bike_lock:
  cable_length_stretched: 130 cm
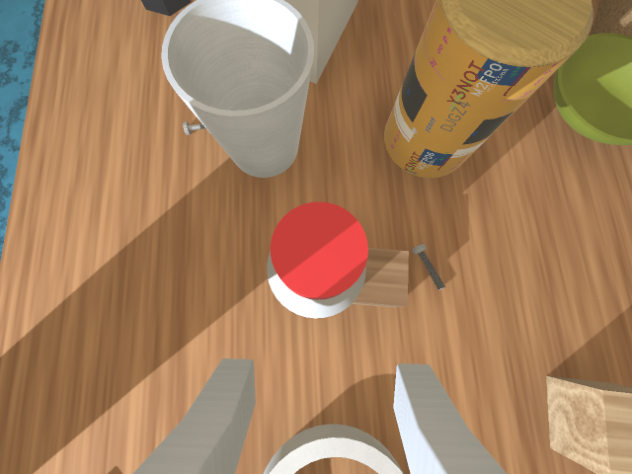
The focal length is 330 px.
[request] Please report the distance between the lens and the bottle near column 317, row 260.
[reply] Maybe 9.9 cm.
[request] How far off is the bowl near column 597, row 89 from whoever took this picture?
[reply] Depth: 26.7 cm.
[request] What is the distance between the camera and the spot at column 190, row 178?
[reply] The camera is 24.6 cm from the spot at column 190, row 178.
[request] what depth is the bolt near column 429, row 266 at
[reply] The bolt near column 429, row 266 sits about 22.7 cm away.
